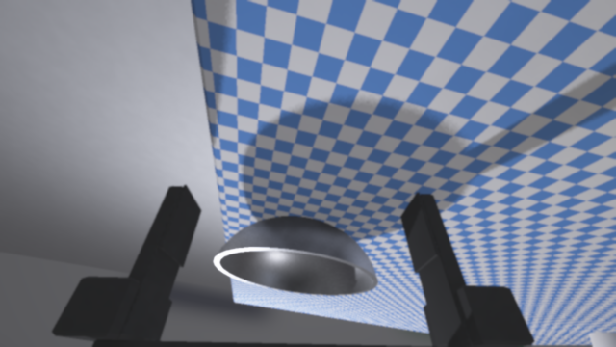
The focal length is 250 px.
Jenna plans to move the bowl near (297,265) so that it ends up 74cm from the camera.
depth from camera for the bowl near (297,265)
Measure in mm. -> 205 millimetres
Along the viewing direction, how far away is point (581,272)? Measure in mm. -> 183 millimetres
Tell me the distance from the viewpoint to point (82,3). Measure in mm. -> 698 millimetres
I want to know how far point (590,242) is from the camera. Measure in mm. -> 146 millimetres
